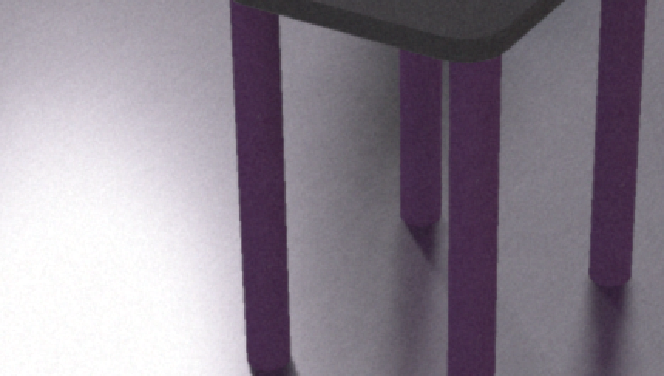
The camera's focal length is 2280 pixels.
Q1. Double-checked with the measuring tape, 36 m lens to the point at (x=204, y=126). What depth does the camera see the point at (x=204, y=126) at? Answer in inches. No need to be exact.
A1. About 36 inches, going by the photo. Is 36 m a typo?

